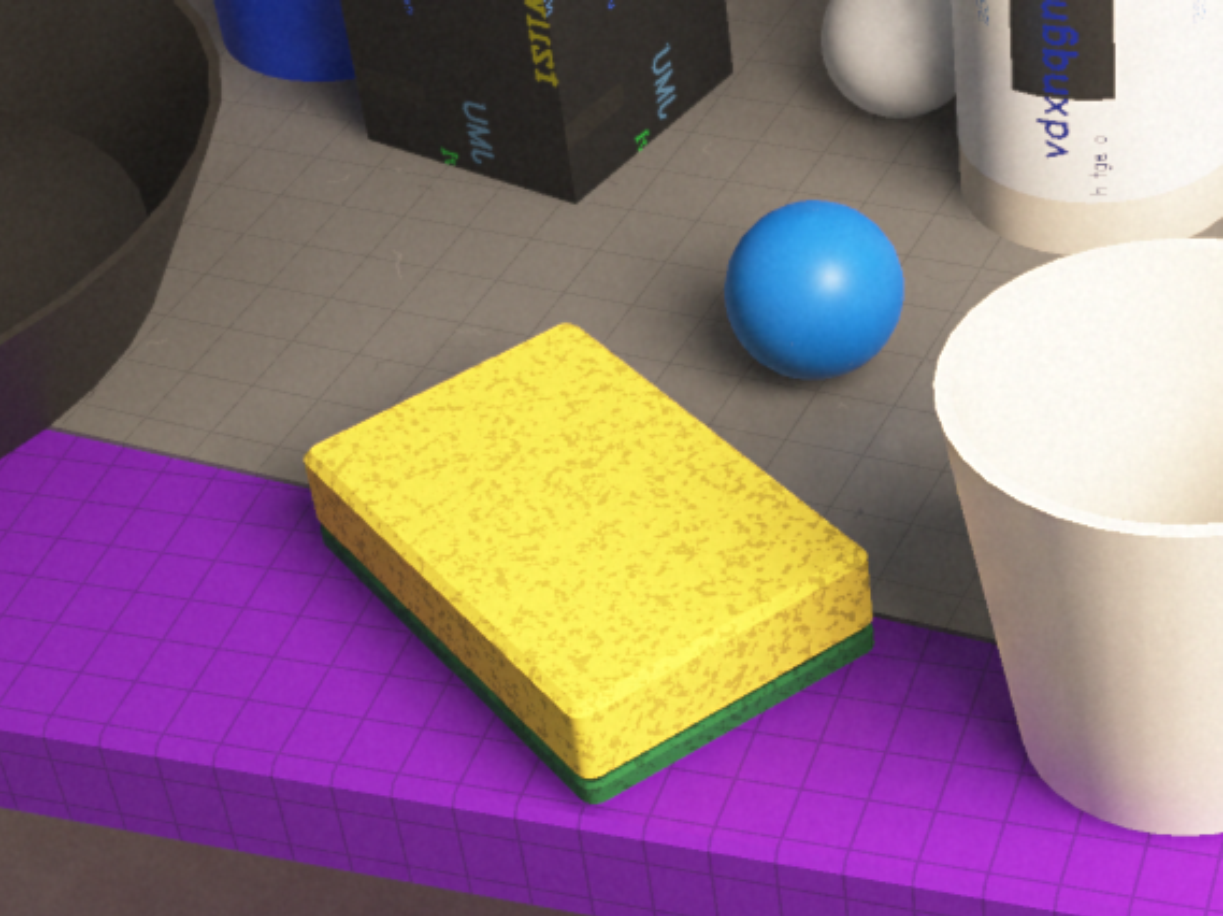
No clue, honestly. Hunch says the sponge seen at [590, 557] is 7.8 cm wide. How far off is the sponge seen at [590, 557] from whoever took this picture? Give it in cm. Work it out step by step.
True size ≈ 7.3 cm
Endpoints: (463, 679), (708, 429)
Size in the image = √((708 - 463)² + (679 - 429)²) = 350 px
Focal length ≈ 2820 px
Depth = focal length · true size / size in the image = 2820 · 7.3 / 350 = 58.8 cm
